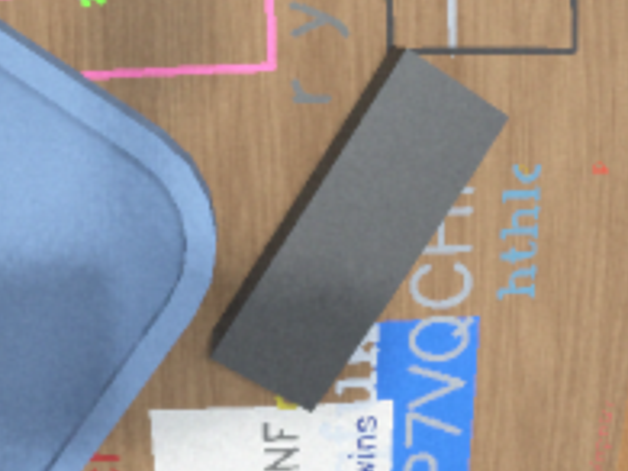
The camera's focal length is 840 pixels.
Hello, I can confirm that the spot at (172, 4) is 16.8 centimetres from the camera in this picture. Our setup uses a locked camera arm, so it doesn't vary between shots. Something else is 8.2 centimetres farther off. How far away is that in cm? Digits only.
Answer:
25
